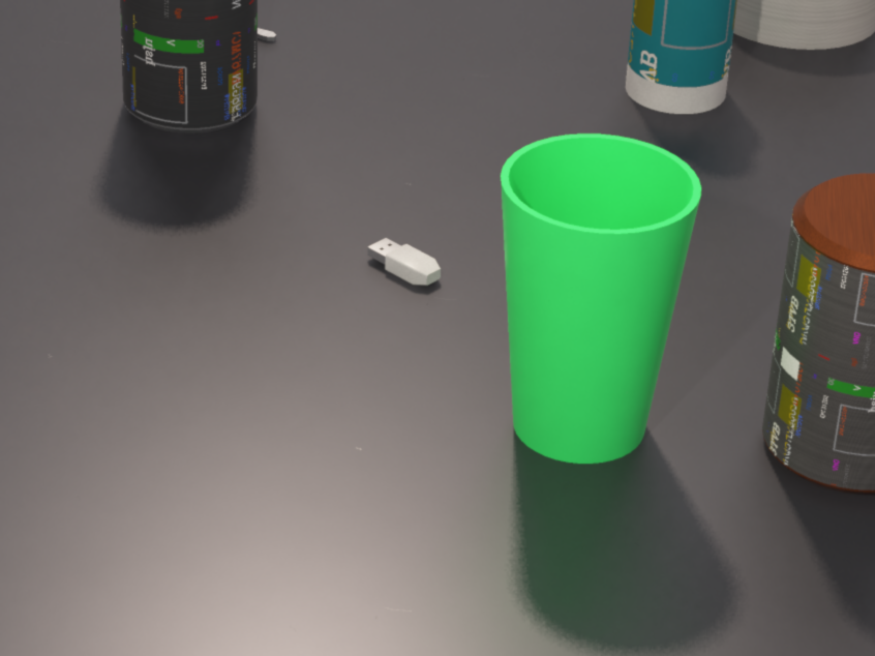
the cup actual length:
13 centimeters
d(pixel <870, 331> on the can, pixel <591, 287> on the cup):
10.8 centimeters
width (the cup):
6.7 centimeters
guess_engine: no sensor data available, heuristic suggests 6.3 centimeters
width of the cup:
6.7 centimeters
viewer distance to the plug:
111.2 centimeters
